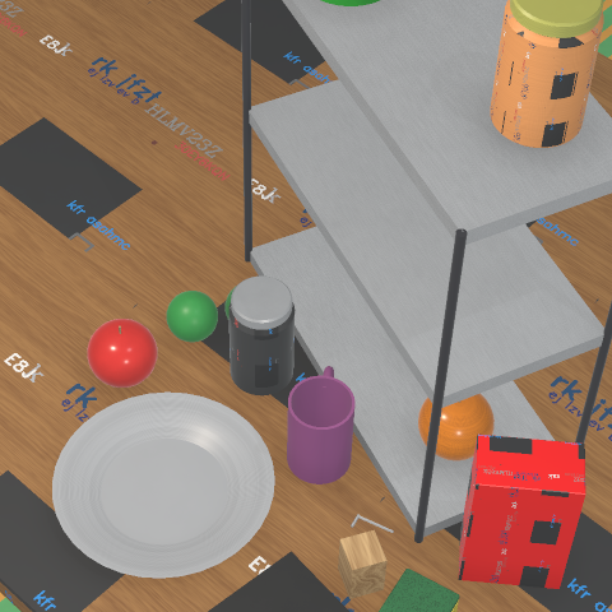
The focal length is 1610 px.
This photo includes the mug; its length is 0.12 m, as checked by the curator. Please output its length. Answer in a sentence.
It's 0.12 m long.
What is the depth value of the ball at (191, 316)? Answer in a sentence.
It's 1.79 m away.
